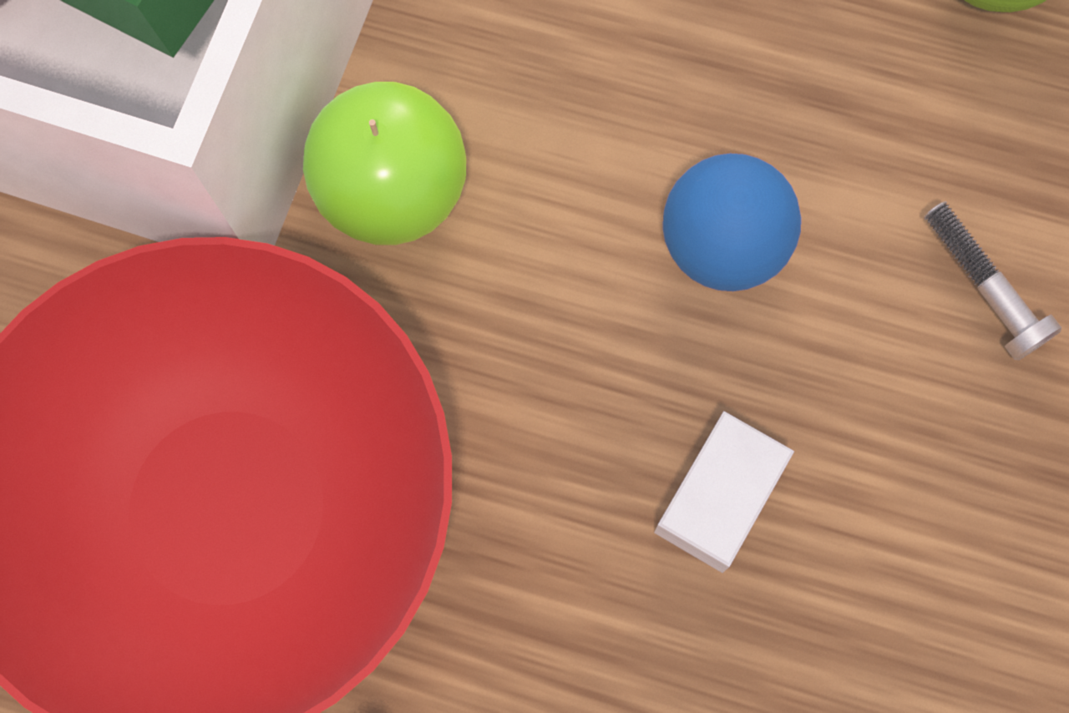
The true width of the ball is 55 mm.
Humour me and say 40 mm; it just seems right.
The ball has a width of 55 mm.
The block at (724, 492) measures 32 mm across.
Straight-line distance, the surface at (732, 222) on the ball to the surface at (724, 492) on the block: 106 mm.
